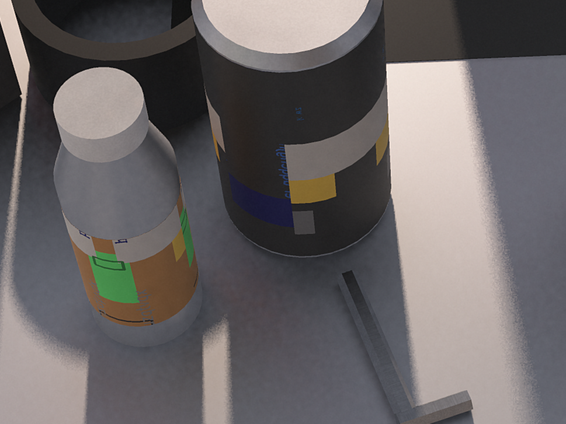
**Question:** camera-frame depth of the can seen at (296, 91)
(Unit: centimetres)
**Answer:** 63.3 cm

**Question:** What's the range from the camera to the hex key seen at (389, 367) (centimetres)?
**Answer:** 68.4 cm

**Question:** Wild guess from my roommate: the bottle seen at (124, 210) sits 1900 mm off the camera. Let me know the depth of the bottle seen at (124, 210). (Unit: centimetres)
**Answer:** 63.3 cm

